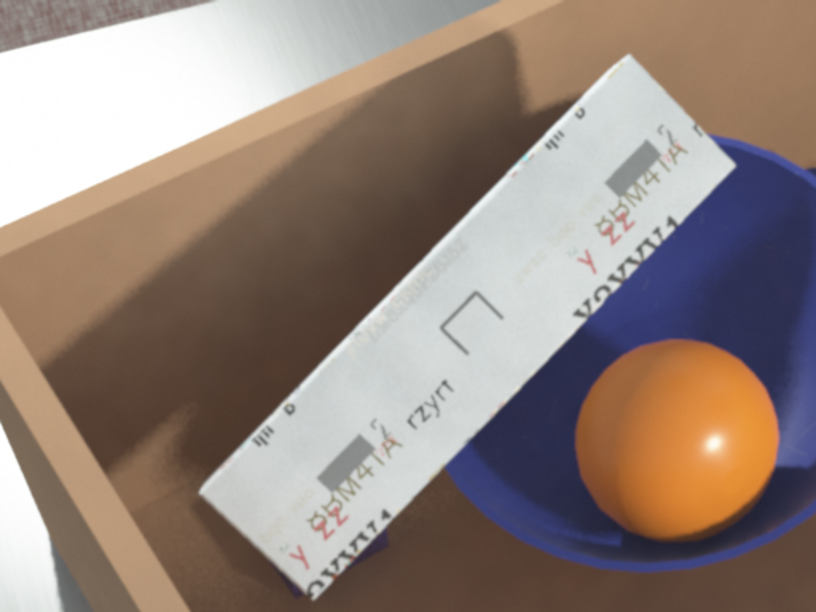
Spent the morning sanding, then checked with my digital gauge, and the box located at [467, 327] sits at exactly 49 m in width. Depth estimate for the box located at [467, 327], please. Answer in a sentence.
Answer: I'd say 556 mm.
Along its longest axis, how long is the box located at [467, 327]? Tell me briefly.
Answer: close to 189 mm
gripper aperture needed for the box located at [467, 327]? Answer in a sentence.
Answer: It looks closer to 49 mm, so I'd double-check that 49 m.
